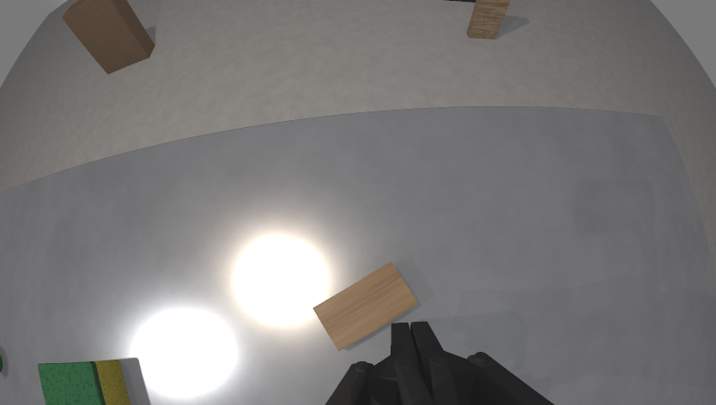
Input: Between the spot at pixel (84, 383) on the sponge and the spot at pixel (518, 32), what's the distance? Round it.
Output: 208 cm
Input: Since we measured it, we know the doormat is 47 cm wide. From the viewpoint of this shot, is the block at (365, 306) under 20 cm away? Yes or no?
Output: yes
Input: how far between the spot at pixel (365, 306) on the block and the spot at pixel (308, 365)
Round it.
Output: 6 cm
